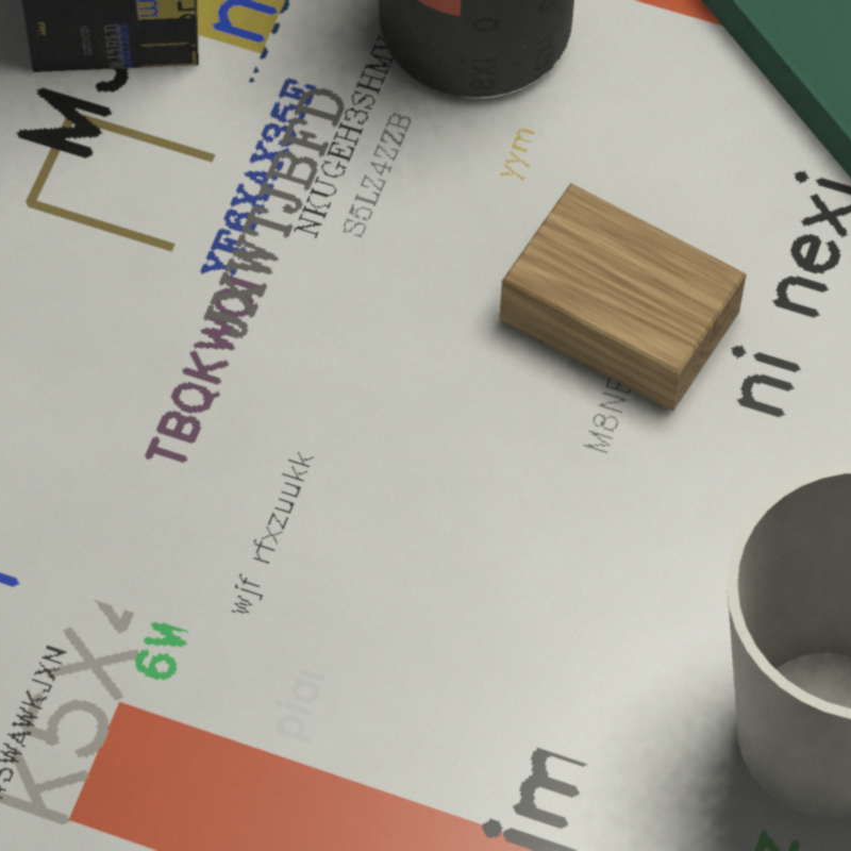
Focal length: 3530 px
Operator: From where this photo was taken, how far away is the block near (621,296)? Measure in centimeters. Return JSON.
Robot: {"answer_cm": 112.9}
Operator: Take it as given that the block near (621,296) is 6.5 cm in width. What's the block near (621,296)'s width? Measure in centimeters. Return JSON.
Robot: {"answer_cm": 6.5}
